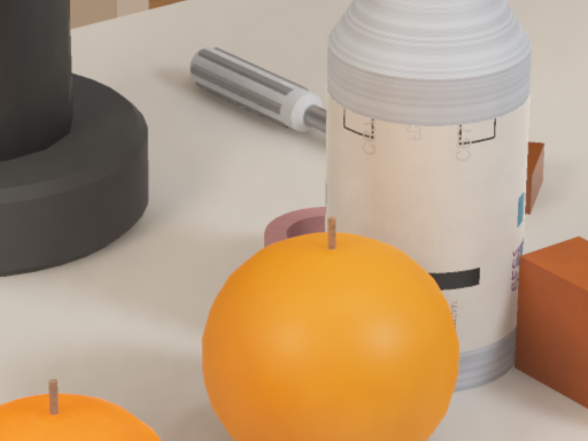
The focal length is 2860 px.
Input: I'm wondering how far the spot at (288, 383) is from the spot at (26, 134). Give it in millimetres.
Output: Around 226 mm.
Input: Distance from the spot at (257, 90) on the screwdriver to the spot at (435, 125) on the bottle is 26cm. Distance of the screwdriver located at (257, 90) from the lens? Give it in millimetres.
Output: Around 1164 mm.
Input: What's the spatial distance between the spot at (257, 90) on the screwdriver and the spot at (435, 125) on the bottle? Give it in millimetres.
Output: 260 mm.
